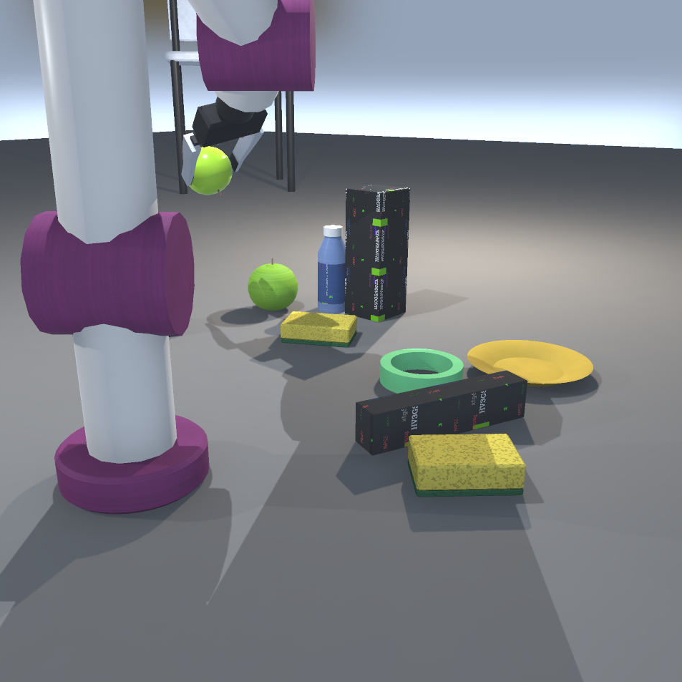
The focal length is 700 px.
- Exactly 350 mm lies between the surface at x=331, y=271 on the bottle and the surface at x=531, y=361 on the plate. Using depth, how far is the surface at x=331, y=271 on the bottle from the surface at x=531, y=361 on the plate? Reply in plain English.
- I get 350 mm.
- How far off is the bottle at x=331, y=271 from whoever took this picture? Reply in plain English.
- The camera is 1104 mm from the bottle at x=331, y=271.
